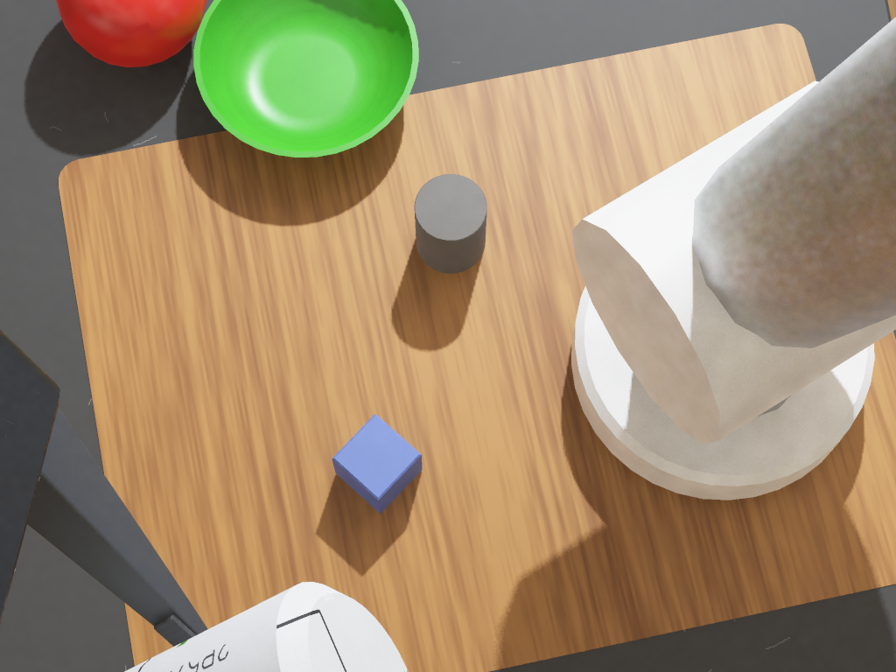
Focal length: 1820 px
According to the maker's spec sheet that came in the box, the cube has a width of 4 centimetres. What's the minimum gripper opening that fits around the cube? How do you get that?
True size = 4.0 cm, as given
There's nothing to calculate: the width is 4.0 cm.
